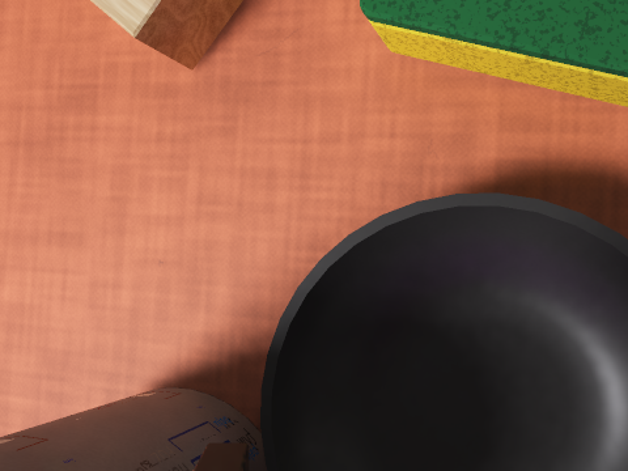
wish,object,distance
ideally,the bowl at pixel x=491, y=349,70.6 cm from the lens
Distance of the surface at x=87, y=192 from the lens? 22.7 cm
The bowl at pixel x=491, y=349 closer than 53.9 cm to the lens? yes
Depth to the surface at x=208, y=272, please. 21.2 cm
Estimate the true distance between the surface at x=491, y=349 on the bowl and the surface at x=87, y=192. 13.6 cm
